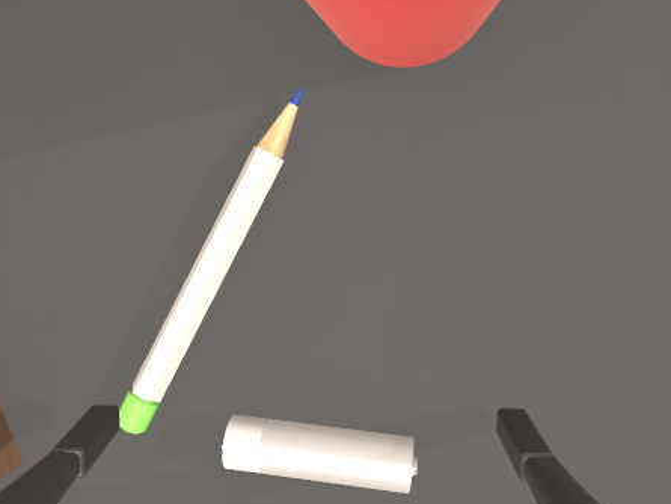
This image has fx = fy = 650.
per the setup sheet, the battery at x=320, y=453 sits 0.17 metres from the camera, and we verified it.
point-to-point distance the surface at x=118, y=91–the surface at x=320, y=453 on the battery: 0.12 metres
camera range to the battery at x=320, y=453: 0.17 metres
